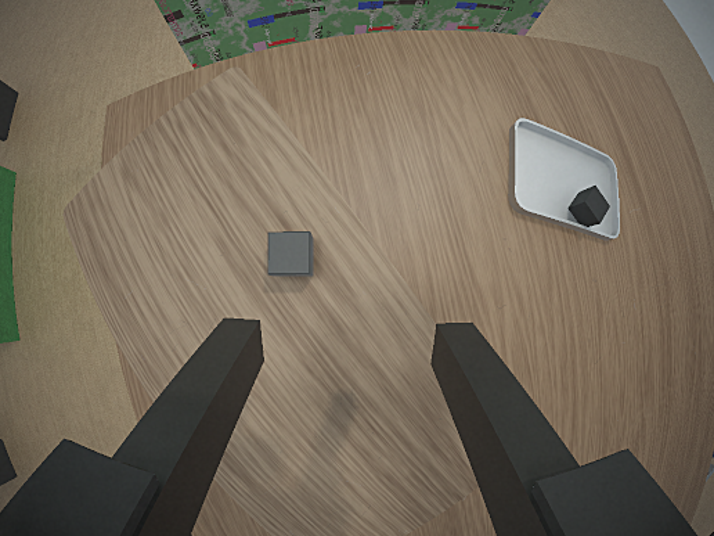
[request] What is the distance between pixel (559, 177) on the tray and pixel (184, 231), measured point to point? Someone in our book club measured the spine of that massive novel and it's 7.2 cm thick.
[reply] ~33.8 cm
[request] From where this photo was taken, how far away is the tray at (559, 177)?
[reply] ~25.4 cm
